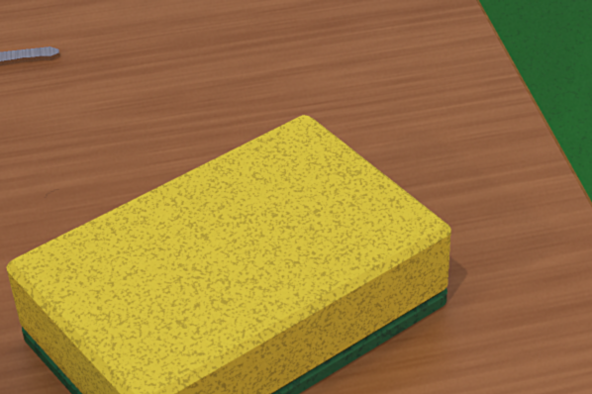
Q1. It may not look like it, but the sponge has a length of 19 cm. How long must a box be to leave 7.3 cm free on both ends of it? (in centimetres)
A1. 33.6 cm.

